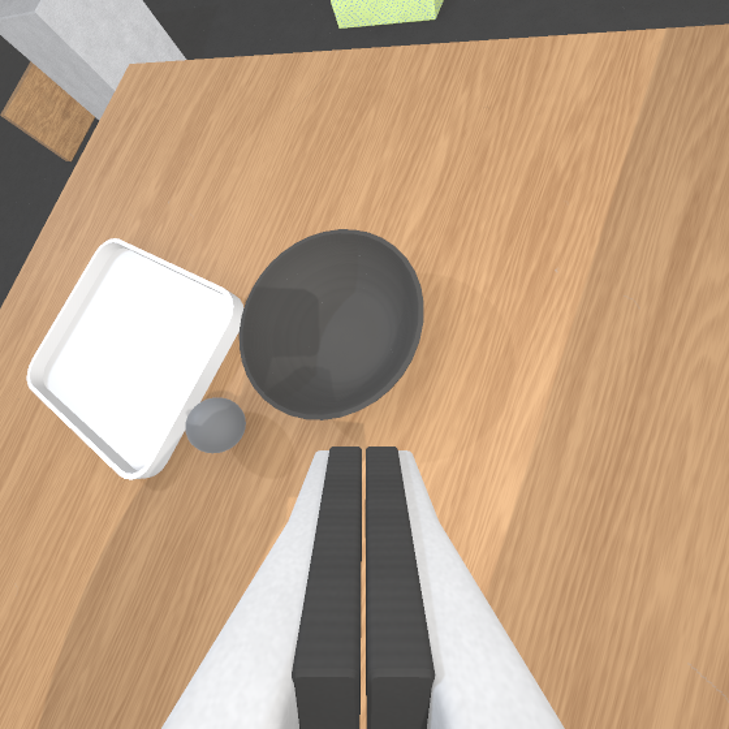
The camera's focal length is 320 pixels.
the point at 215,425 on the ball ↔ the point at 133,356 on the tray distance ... 15 cm
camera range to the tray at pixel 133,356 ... 30 cm
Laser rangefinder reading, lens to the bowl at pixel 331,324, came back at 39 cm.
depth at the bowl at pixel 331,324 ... 39 cm
